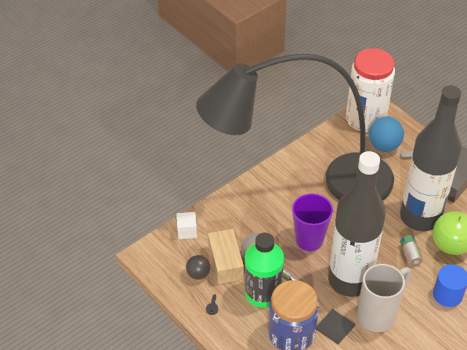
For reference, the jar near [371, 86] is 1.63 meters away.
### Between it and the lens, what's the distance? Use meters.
1.63 meters

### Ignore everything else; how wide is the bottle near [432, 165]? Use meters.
0.07 meters

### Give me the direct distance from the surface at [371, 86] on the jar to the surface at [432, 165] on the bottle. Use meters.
0.25 meters

